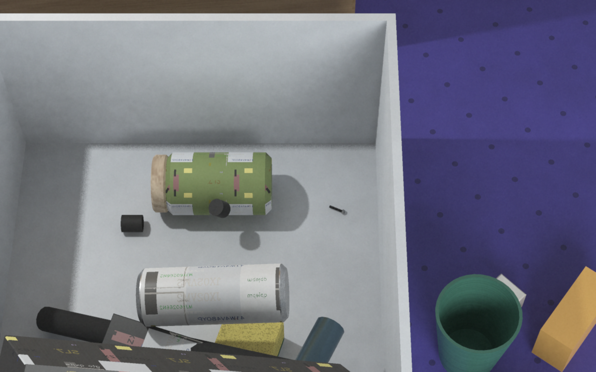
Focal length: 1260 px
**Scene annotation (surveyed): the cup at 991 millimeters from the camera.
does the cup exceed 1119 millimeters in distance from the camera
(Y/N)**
N.

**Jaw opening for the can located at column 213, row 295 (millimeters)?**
41 millimeters.

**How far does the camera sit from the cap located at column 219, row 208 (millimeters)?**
1004 millimeters.

